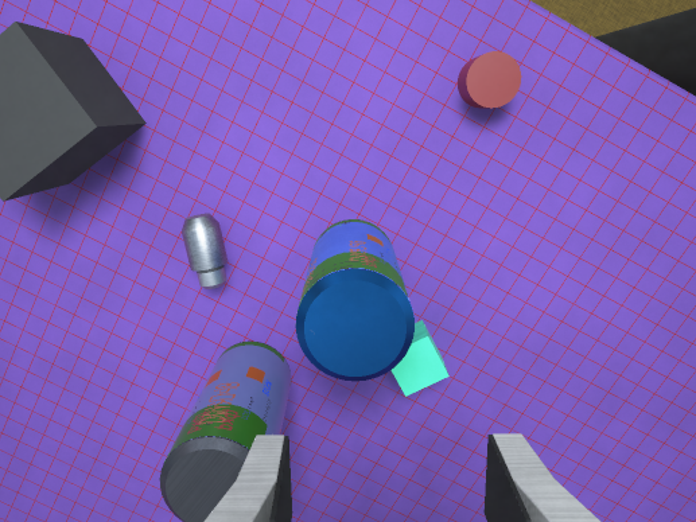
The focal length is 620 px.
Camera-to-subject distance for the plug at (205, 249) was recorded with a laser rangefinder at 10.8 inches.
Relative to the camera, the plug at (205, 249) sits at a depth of 10.8 inches.
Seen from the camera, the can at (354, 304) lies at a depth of 7.7 inches.
